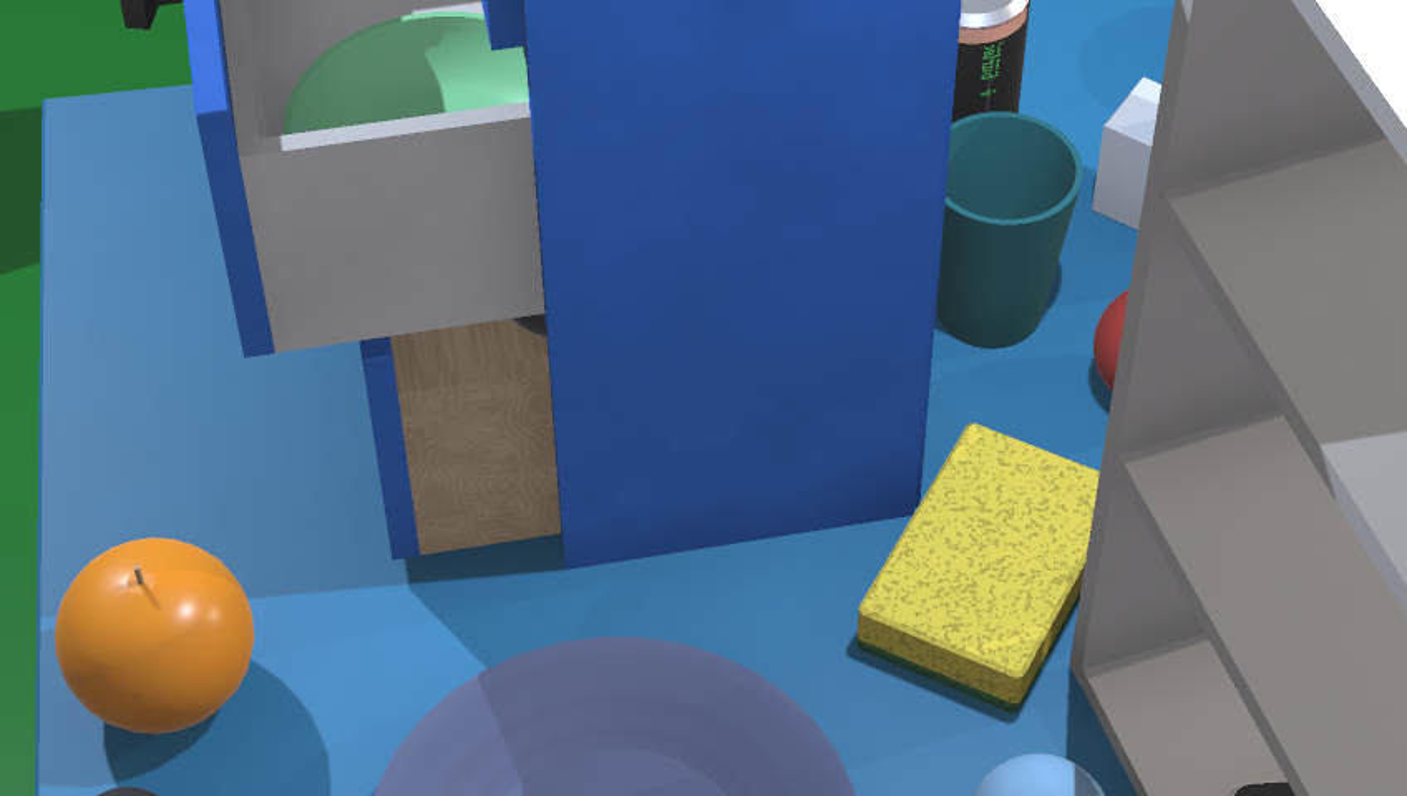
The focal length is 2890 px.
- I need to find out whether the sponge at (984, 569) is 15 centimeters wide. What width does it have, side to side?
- I'd put it at 7.7 centimeters.
